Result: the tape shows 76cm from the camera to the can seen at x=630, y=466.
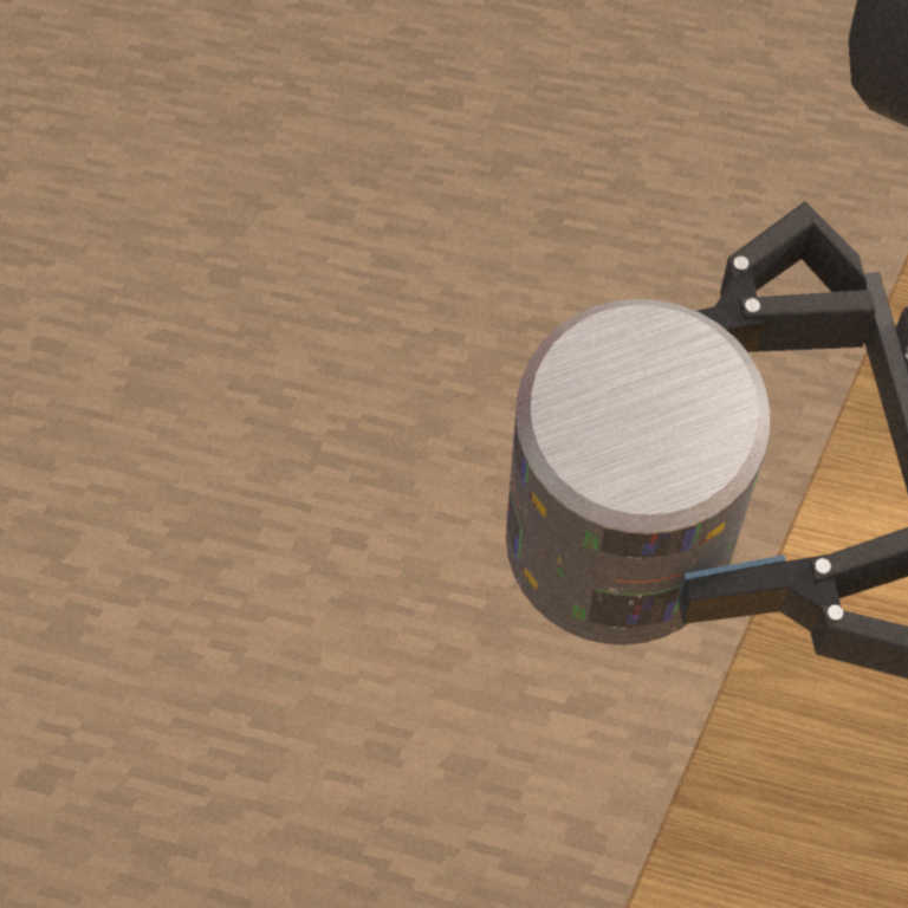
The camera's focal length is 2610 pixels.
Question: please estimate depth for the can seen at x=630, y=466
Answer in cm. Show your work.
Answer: Depth = 76.0 cm (from the question)
So the depth is 76.0 cm.
